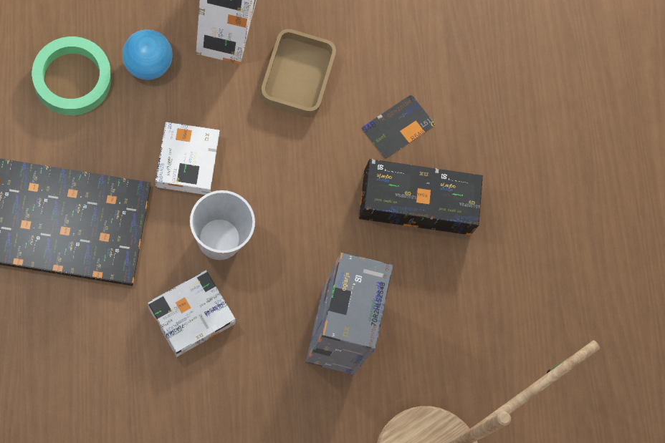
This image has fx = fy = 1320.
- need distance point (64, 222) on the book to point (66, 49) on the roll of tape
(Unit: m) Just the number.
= 0.24
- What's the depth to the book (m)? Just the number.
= 1.7
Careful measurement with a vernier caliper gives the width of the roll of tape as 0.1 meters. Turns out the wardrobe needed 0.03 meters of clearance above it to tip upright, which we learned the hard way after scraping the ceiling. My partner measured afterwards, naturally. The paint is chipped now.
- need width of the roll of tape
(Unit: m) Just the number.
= 0.1
